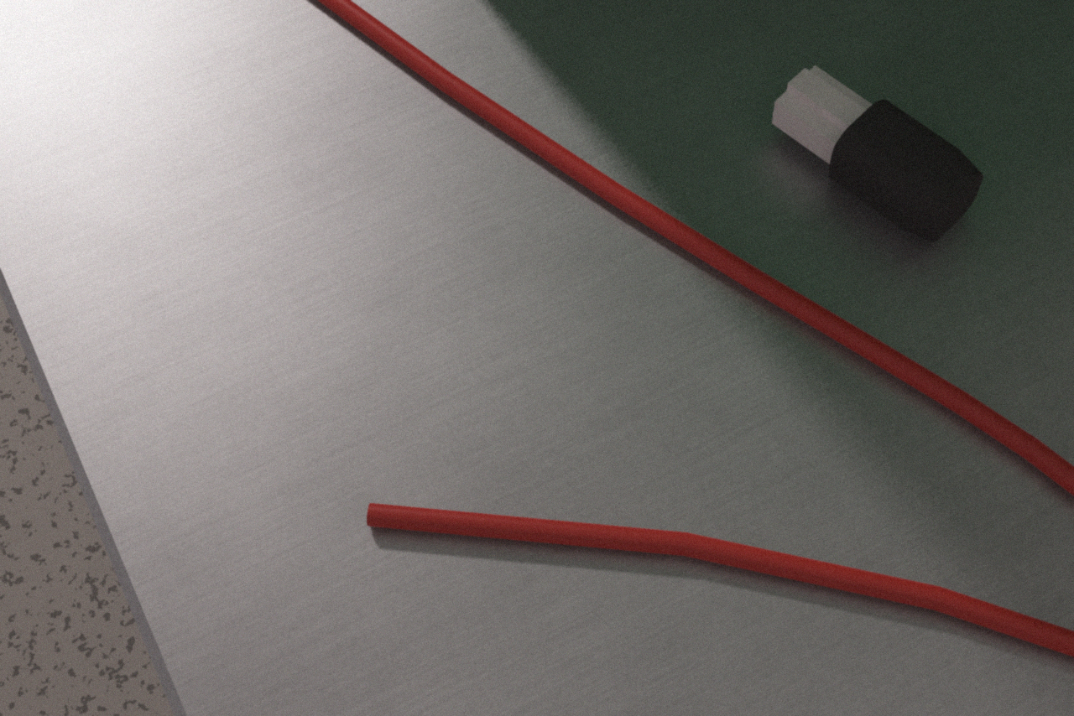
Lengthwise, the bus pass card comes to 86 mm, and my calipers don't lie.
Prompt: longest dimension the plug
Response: close to 40 mm

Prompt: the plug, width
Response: Probably around 17 mm.

